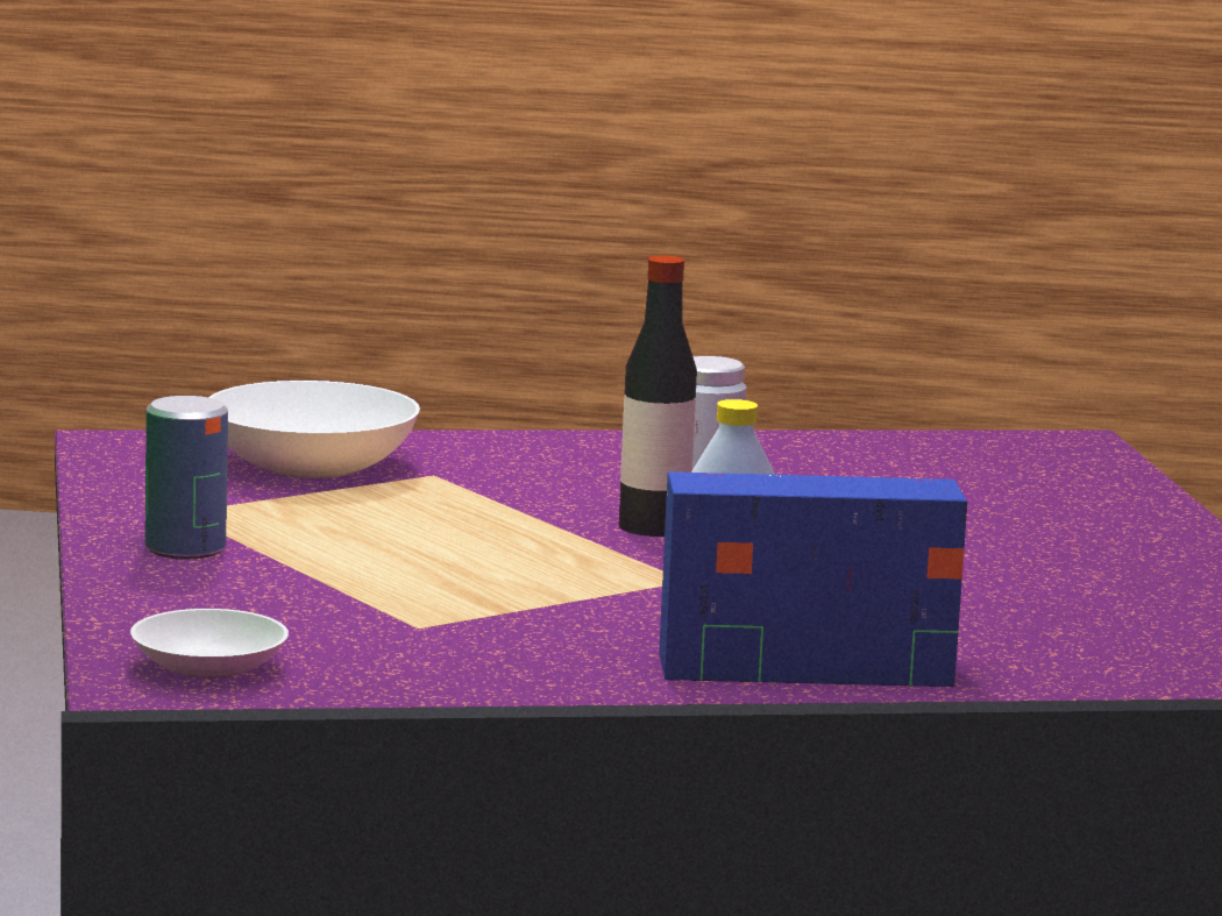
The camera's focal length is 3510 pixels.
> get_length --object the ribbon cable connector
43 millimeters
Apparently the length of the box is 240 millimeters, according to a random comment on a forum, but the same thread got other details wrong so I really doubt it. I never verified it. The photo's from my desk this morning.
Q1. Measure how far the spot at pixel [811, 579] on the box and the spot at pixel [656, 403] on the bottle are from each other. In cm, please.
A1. 39cm.

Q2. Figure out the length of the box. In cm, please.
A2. 22cm.

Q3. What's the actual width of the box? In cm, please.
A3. 15cm.

